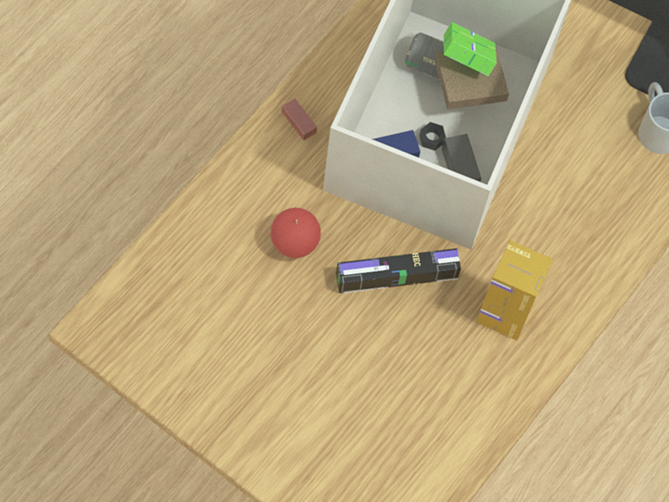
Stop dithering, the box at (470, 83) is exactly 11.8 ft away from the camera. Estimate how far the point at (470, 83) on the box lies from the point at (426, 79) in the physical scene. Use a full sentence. The Euclidean distance from the point at (470, 83) on the box to the point at (426, 79) measures 0.5 ft.
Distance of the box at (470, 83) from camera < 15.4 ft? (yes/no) yes
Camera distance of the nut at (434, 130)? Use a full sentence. The z-distance from the camera to the nut at (434, 130) is 12 ft.
